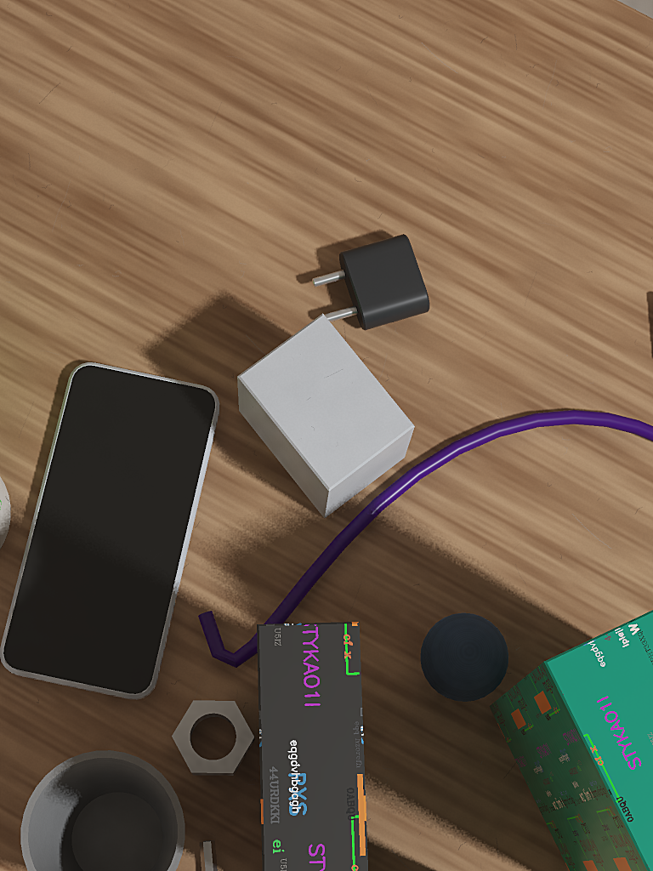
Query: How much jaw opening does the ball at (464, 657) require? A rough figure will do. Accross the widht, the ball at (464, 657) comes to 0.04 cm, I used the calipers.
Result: It looks closer to 0.04 metres, so I'd double-check that 0.04 cm.
